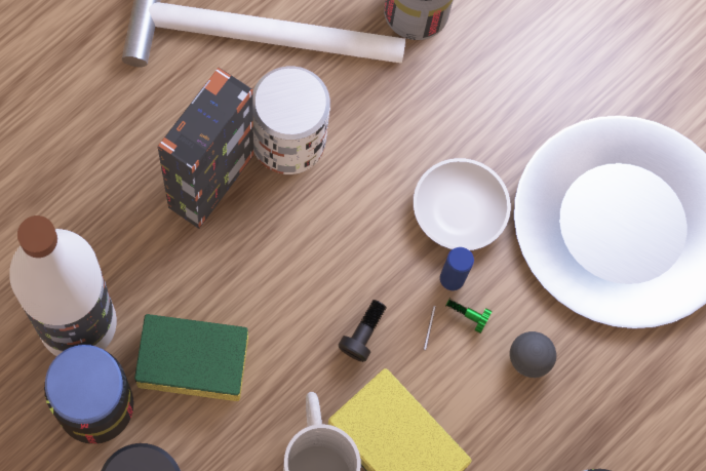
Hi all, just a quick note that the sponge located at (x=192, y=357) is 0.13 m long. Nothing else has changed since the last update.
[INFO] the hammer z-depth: 2.11 m.
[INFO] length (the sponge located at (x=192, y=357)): 0.13 m.
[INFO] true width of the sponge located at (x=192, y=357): 0.09 m.
